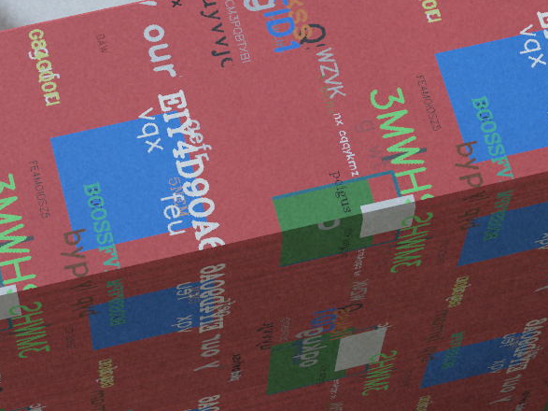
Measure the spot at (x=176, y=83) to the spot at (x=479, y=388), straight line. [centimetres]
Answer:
About 14.1 centimetres, straight-line.
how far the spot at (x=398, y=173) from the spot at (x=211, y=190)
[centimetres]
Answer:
Roughly 3.4 centimetres.
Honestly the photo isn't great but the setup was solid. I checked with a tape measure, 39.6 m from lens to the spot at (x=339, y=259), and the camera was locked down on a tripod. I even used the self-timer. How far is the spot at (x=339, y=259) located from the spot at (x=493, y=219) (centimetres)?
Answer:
That's roughly 3 centimetres.
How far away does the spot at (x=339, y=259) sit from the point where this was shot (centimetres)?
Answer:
Roughly 39.6 centimetres. The 39.6 m figure must have the wrong number or unit.
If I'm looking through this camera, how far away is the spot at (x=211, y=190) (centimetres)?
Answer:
Around 38.2 centimetres.
